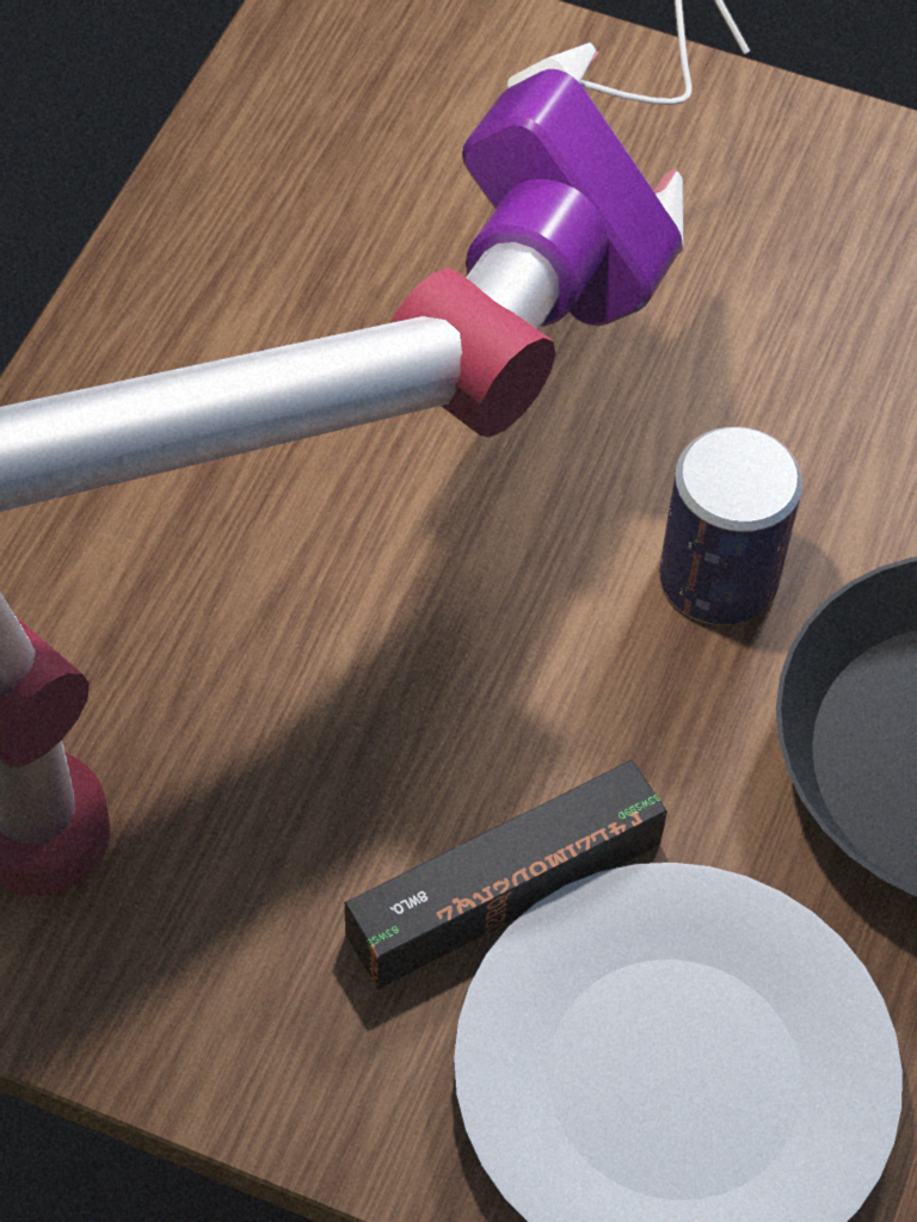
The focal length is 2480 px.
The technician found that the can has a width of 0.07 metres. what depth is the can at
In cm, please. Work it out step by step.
Physical span ≈ 7.0 cm (your figure)
Edges: (669, 514), (790, 538)
Span in pixels = √((790 - 669)² + (538 - 514)²) = 123 px
Distance = focal length × physical span / span in pixels = 2480 × 7.0 / 123 = 141.1 cm
